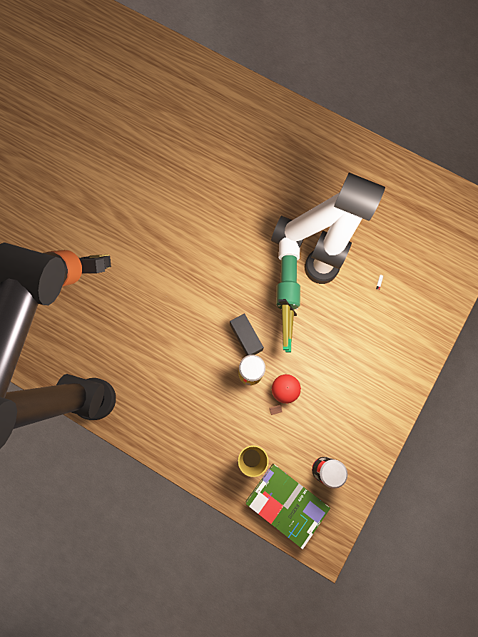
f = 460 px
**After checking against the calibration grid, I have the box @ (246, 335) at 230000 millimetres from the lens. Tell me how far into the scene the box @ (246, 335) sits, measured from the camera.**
I think there's been a mix-up: it looks like 1217 millimetres, not 230000 millimetres.

